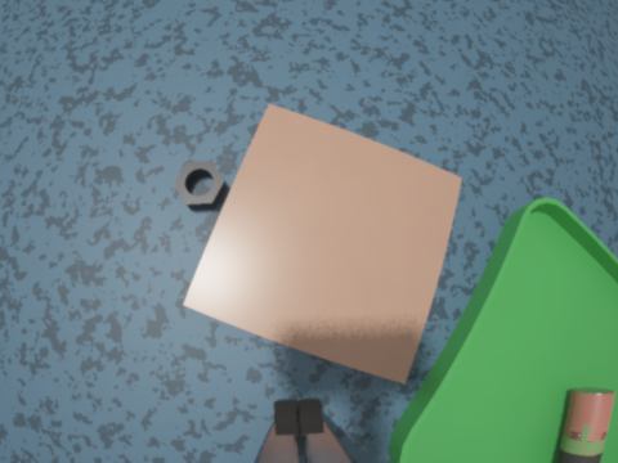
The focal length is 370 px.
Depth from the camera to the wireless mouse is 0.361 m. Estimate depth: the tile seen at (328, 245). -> Maybe 0.158 m.
